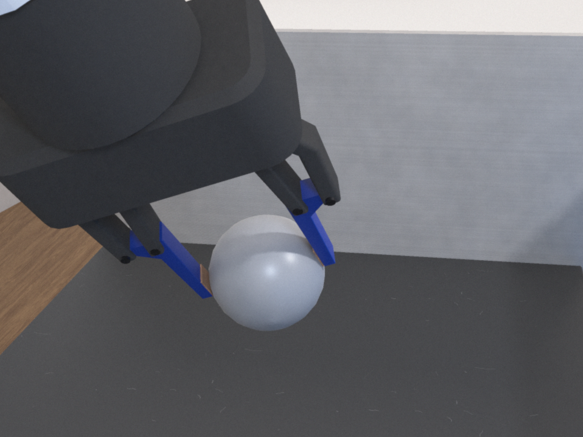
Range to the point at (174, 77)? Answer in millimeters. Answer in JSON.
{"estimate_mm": 314}
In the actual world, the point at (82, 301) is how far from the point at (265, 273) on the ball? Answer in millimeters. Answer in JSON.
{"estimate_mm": 730}
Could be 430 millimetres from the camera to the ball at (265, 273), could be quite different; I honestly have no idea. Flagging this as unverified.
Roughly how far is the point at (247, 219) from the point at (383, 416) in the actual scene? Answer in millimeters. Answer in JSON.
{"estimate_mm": 477}
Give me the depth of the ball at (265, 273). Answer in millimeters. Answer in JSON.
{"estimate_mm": 433}
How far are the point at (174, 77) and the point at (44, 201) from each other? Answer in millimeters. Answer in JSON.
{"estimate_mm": 77}
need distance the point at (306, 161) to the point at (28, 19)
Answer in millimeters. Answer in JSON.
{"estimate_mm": 142}
